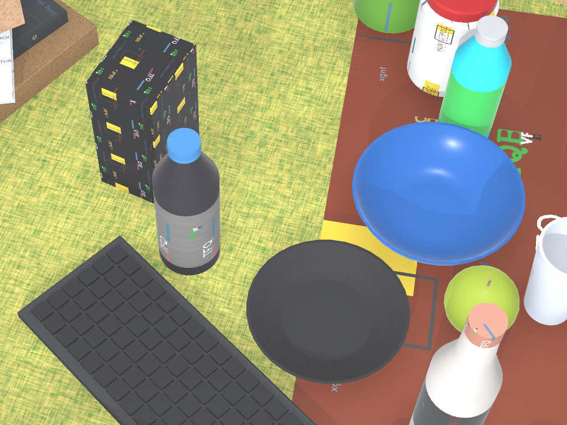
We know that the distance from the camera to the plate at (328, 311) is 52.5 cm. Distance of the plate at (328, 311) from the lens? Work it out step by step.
Distance ≈ 52.5 cm (from the question)
So the depth is 52.5 cm.
